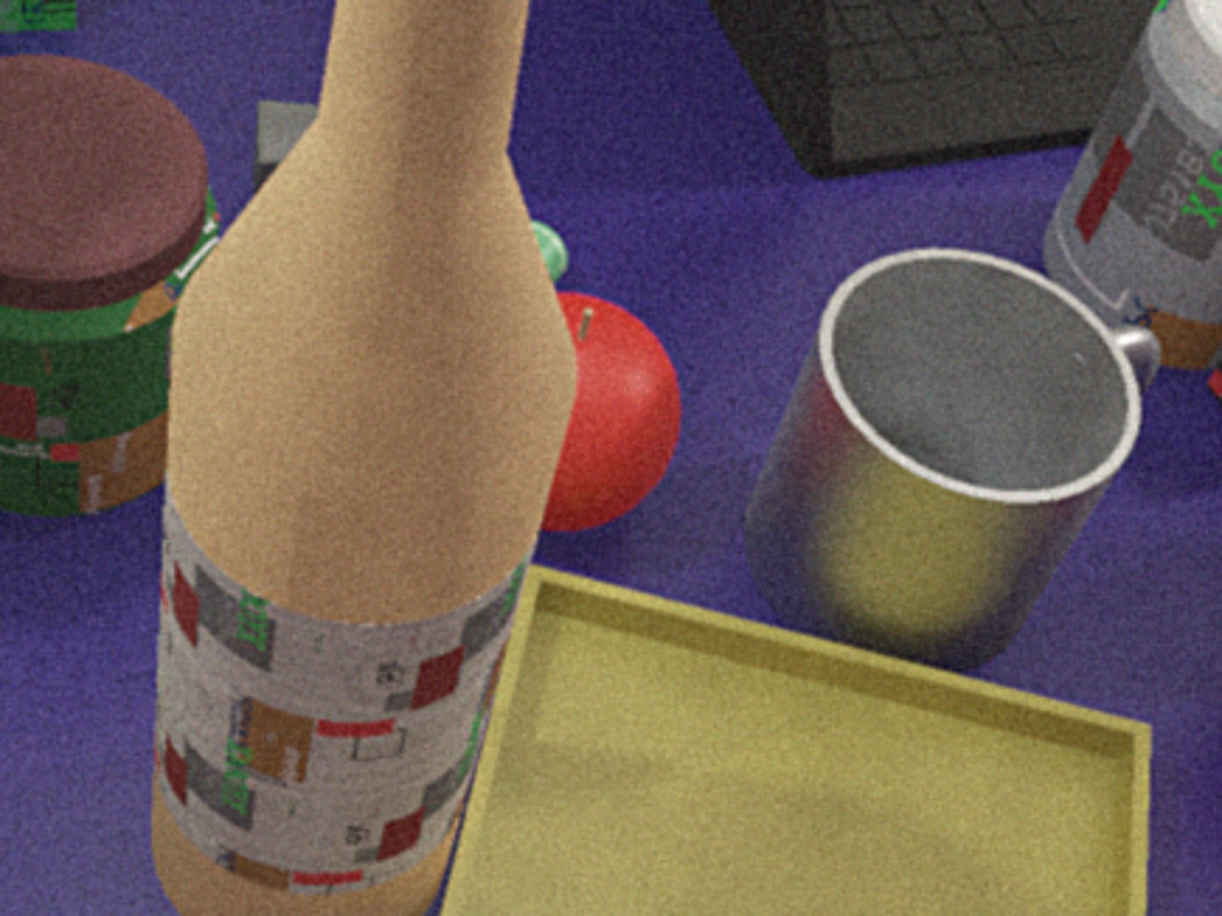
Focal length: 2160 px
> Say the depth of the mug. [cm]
64.9 centimetres
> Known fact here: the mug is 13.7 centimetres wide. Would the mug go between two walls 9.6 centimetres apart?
no
